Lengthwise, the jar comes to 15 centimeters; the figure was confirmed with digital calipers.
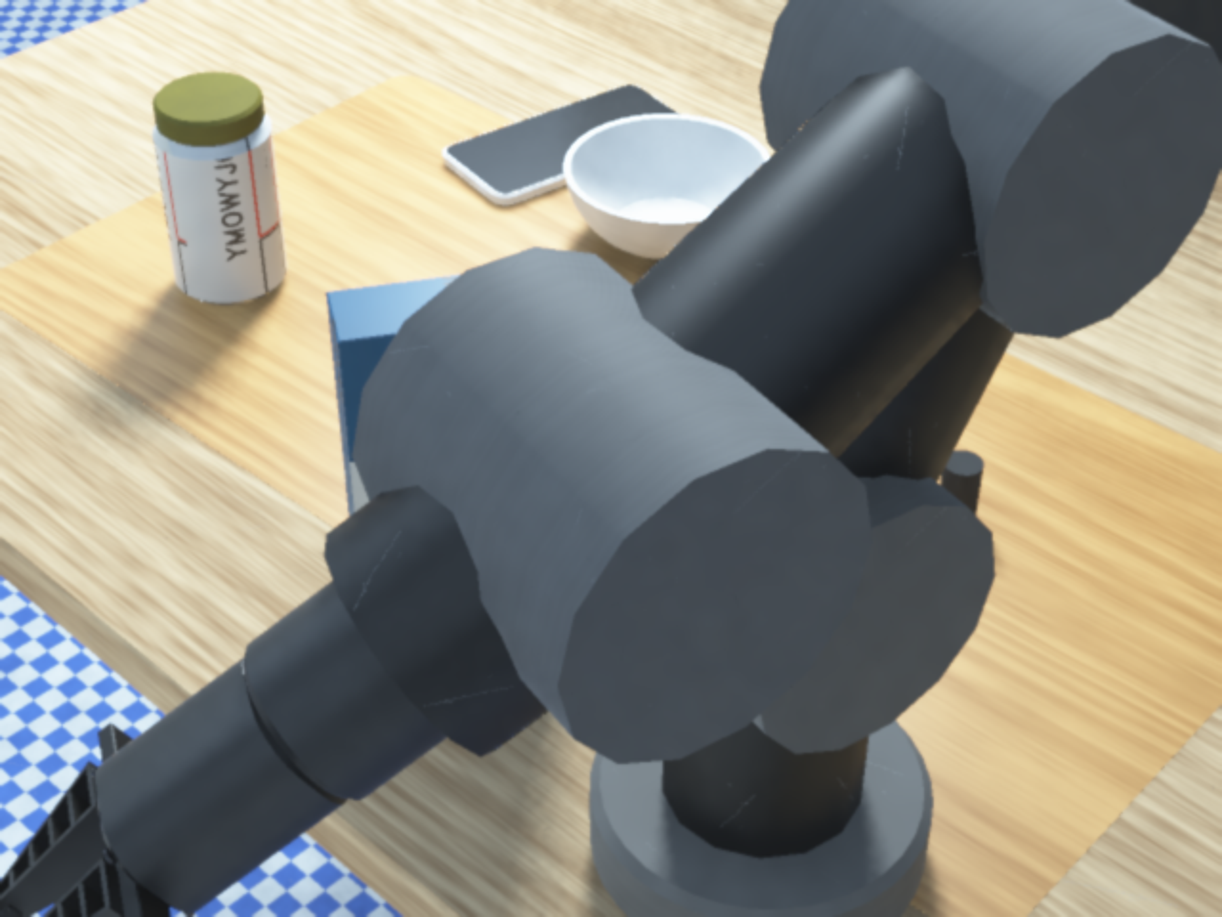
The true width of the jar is 7.1 centimeters.
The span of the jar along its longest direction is 15 centimeters.
